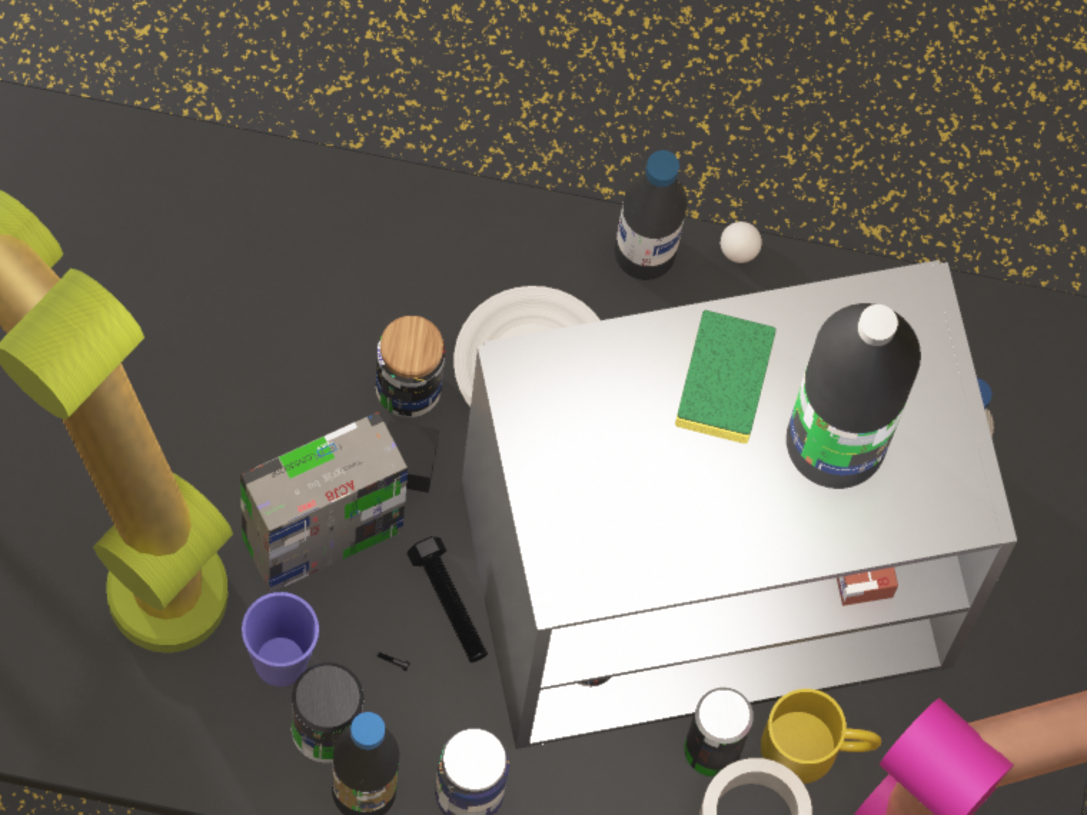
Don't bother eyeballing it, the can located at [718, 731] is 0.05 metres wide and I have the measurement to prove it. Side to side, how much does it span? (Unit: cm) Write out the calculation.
True size = 5.0 cm, as given
So the width is 5.0 cm.
